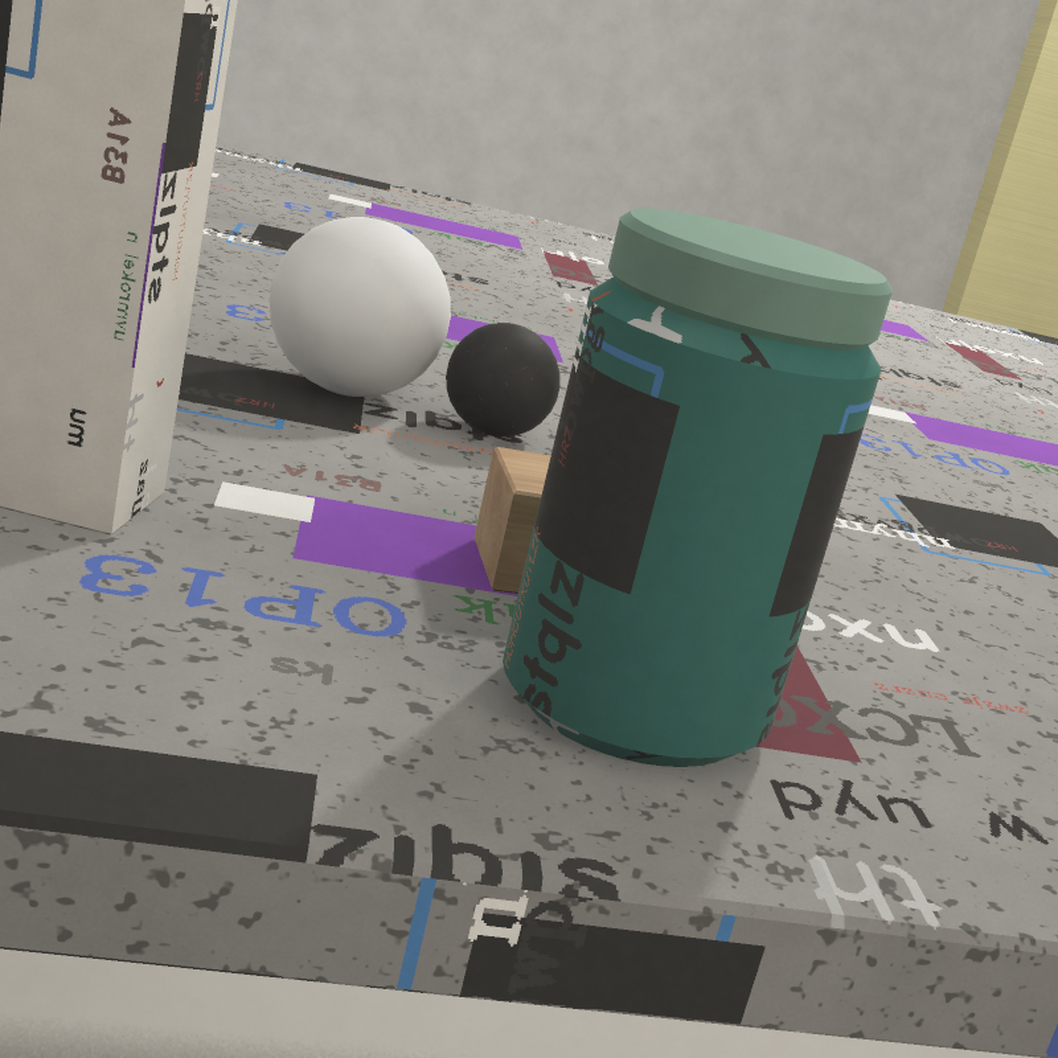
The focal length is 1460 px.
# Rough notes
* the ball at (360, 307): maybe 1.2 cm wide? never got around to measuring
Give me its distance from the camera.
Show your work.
Real span ~ 6.4 cm
Edges: (270, 306), (450, 306)
Span in the image = 450 - 270 = 180 px
Depth = focal length * real span / span in the image = 1460 * 6.4 / 180 = 51.9 cm
